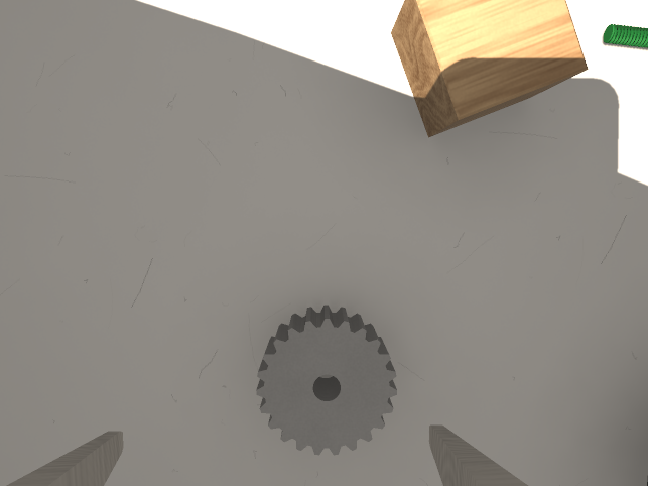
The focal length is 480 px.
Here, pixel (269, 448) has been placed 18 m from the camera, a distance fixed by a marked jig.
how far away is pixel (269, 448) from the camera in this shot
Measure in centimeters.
About 17.6 cm, going by the photo. Is 18 m a typo?
